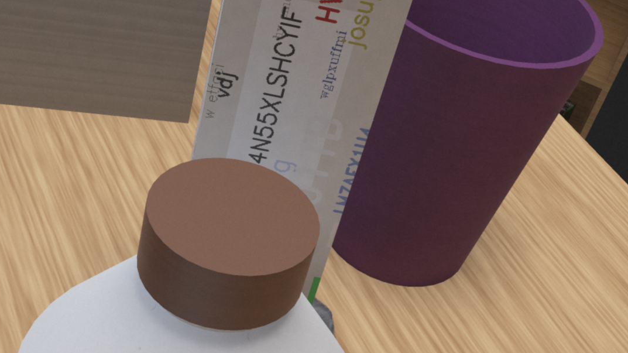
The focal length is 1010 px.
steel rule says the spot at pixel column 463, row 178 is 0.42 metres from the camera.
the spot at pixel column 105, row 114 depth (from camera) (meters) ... 0.52
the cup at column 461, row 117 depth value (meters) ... 0.4
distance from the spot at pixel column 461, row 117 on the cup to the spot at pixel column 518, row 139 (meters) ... 0.03
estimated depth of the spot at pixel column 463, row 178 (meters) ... 0.42
